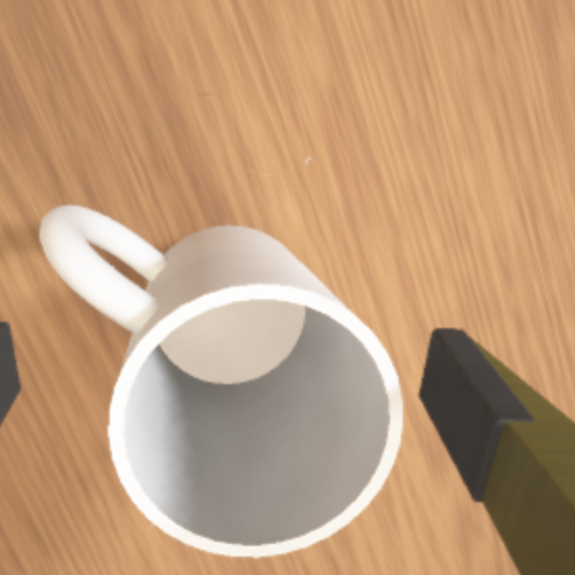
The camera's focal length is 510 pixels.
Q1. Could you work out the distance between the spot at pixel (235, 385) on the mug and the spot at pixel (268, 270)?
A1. 9.3 centimetres

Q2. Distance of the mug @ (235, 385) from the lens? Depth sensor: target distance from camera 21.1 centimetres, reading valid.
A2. 21.1 centimetres

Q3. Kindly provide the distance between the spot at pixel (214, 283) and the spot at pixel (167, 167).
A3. 8.9 centimetres

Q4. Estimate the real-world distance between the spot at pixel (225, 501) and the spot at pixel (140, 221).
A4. 10.5 centimetres

